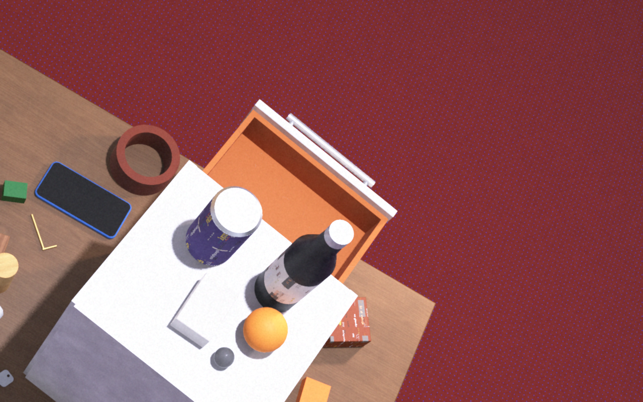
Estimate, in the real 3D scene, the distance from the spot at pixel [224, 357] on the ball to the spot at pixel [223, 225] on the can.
0.17 m.
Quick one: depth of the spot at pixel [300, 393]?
2.08 m.
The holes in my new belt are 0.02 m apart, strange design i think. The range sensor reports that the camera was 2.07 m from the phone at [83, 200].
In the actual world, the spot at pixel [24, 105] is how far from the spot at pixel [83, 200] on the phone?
0.18 m.
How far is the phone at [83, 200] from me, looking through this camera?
2.07 m.
